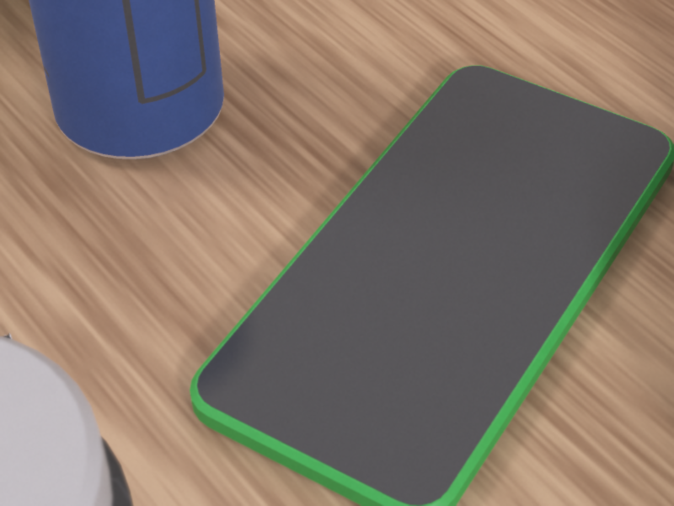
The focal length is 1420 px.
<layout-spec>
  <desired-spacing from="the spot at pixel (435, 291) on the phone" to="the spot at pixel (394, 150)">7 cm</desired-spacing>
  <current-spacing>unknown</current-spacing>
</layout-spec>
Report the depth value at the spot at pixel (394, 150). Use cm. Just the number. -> 42
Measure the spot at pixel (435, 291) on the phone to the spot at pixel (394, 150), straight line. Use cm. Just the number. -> 6
